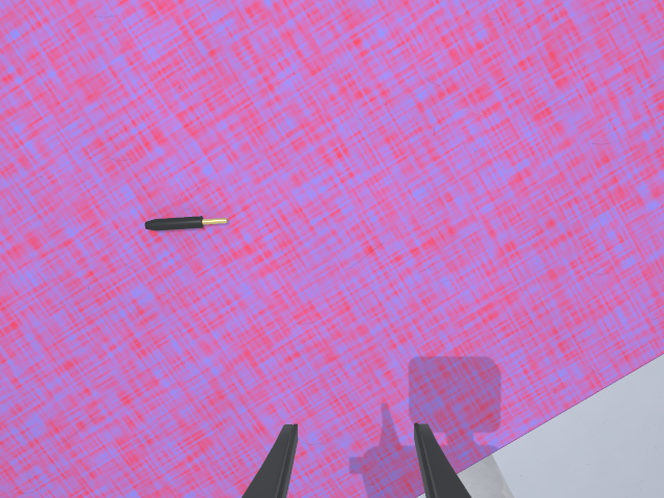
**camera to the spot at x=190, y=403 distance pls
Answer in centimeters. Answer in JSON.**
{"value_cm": 44.3}

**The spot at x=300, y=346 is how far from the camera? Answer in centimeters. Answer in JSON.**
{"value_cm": 43.5}

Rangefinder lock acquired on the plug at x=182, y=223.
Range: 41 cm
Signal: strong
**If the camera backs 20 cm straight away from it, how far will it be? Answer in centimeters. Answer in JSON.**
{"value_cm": 61}

